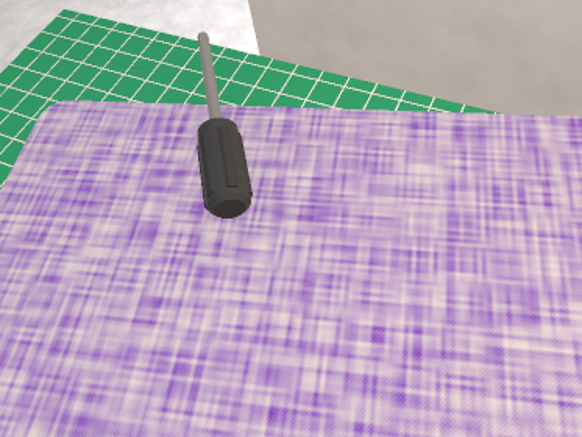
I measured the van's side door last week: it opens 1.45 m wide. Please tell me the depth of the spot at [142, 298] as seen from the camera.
approximately 0.27 m

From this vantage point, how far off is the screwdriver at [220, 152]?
approximately 0.28 m

